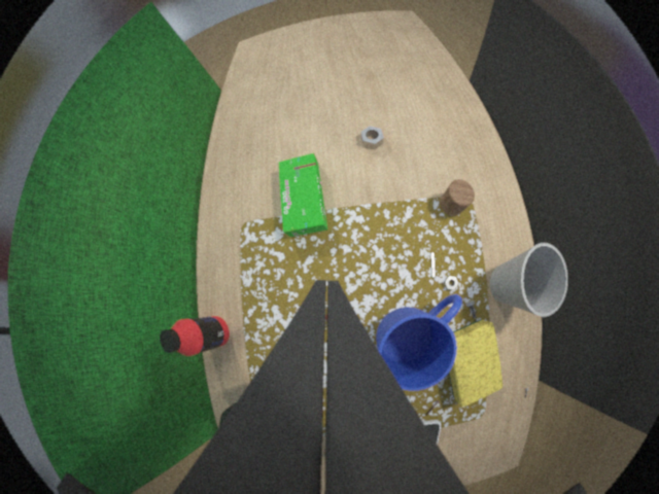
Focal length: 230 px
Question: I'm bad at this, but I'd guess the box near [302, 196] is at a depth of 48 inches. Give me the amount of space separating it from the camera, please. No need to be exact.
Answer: 12 inches

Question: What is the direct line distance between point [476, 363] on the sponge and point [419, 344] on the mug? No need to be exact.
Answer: 3 inches

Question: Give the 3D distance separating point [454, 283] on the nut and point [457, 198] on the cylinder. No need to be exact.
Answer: 4 inches

